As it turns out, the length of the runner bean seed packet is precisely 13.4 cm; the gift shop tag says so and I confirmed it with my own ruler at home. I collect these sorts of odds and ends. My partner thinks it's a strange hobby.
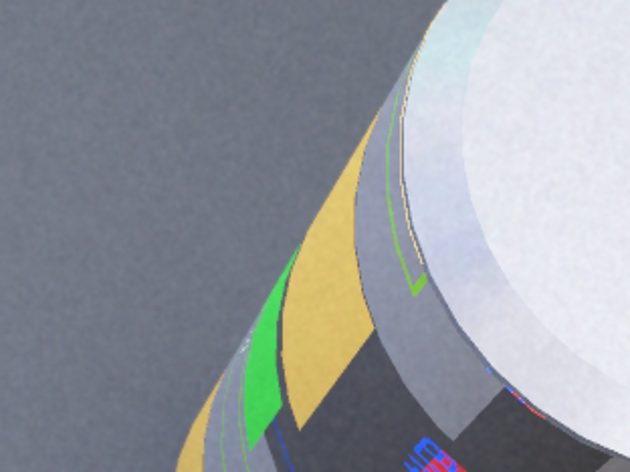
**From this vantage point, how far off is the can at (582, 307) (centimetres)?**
Its depth is about 21.6 cm.

